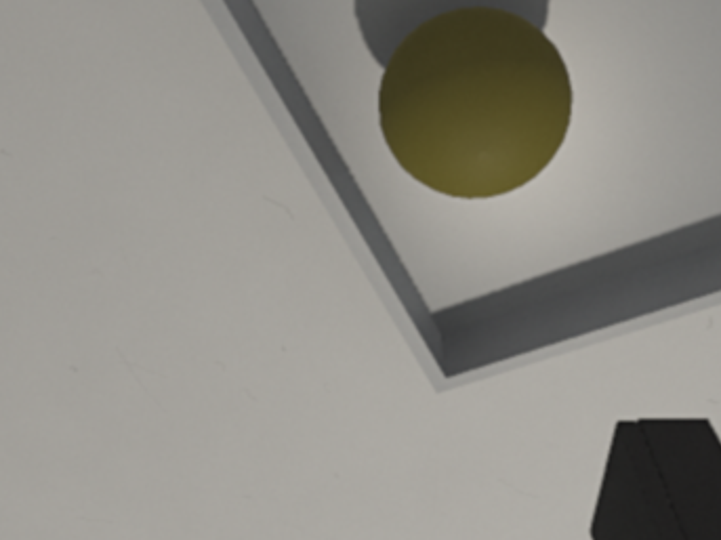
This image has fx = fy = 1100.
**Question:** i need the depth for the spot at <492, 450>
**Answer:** 13.1 inches

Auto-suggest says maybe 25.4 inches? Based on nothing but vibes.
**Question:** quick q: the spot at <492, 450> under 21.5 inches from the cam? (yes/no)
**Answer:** Yes

